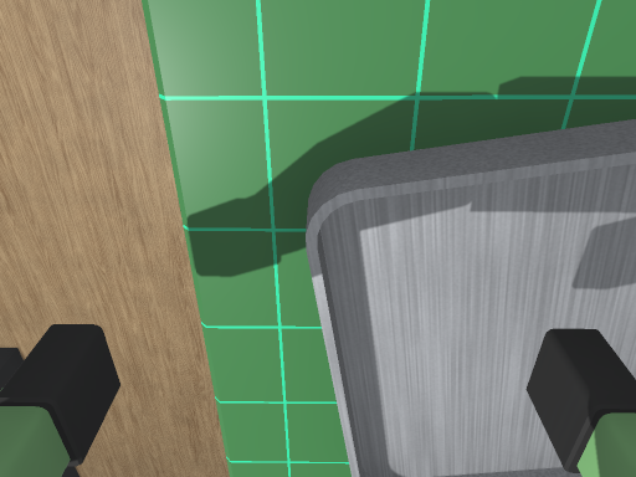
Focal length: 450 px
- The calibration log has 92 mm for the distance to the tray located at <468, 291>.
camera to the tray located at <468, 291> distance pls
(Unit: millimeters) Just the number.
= 92
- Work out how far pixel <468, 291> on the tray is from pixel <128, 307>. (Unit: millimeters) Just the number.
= 815
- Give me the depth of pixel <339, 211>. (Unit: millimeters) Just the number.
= 83
